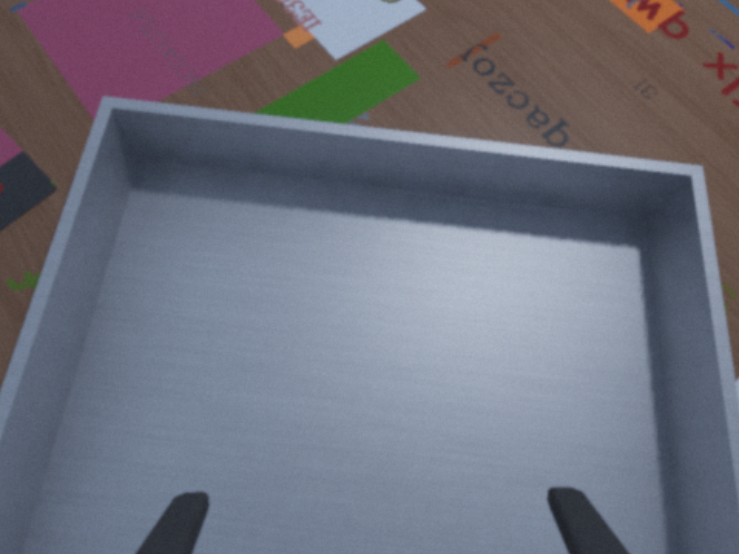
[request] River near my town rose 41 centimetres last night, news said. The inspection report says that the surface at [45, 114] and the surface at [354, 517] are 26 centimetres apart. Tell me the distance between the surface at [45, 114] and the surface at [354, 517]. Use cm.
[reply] 26
